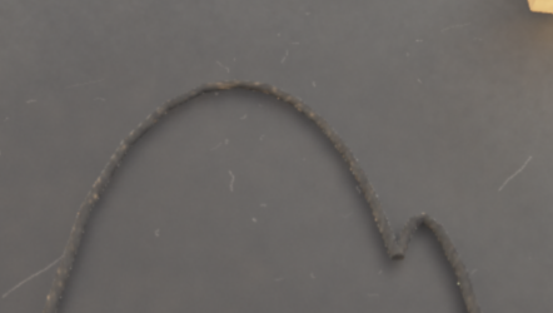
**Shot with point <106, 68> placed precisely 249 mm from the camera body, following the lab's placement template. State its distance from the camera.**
249 mm

